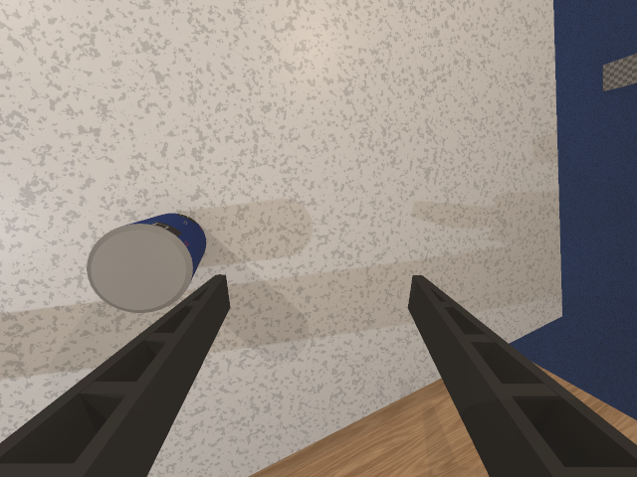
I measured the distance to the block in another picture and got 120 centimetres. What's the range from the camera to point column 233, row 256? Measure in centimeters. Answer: Roughly 32.7 centimetres from the viewpoint.
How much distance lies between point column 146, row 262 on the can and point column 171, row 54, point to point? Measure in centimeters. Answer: Approximately 22.6 centimetres.
